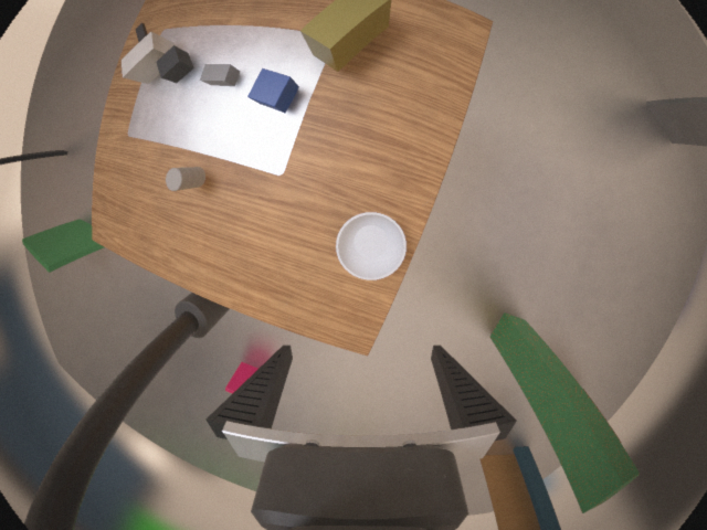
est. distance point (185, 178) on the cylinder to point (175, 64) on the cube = 8.4 in
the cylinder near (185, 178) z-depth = 12.8 in
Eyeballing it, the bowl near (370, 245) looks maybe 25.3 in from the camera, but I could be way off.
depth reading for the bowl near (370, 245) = 15.8 in
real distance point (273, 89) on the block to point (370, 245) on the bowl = 10.7 in
